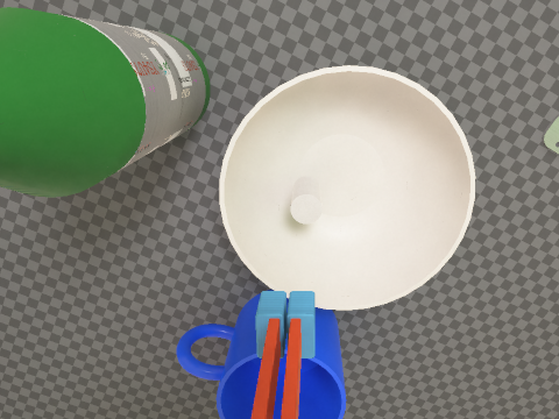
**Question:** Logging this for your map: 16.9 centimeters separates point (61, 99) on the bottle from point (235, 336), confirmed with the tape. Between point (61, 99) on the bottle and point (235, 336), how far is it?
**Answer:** 16.9 centimeters.

